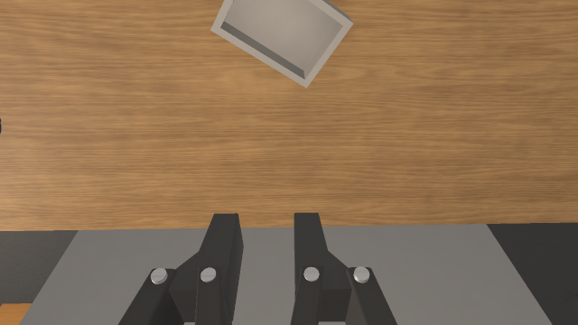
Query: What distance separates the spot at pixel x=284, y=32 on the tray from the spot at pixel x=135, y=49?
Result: Roughly 17.3 cm.
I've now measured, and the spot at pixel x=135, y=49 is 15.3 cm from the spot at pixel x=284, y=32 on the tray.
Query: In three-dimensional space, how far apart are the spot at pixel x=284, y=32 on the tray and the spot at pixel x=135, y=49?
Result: Straight line: 15.3 cm.
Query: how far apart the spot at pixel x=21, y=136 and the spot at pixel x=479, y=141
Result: It comes to 56.8 cm.
